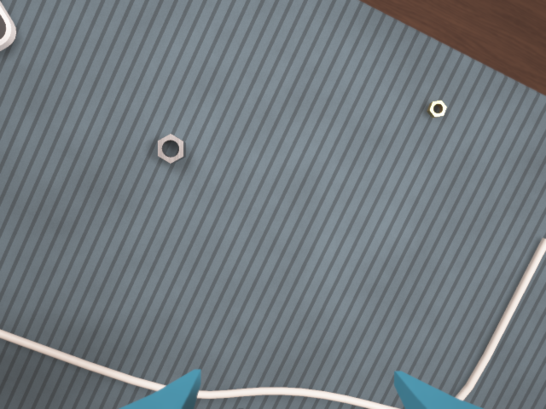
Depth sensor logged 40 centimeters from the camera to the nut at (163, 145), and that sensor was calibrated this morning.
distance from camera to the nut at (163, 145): 40 centimeters
